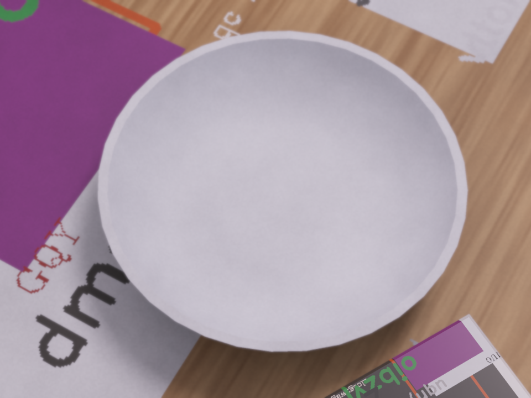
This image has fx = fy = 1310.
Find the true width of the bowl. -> I'd estimate 0.112 meters.
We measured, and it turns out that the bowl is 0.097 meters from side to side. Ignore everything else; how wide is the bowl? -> The stated value is 0.097 meters.
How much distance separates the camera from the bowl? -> It's 0.363 meters away.
